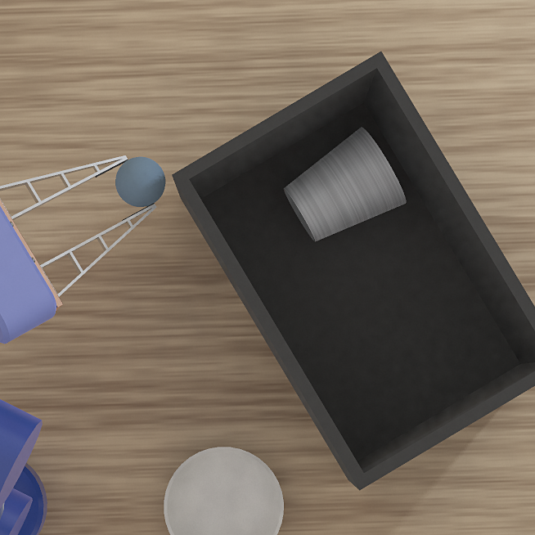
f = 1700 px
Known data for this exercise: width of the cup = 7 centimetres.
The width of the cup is 7 centimetres.
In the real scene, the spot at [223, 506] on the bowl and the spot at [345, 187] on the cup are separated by 24 centimetres, point to point.
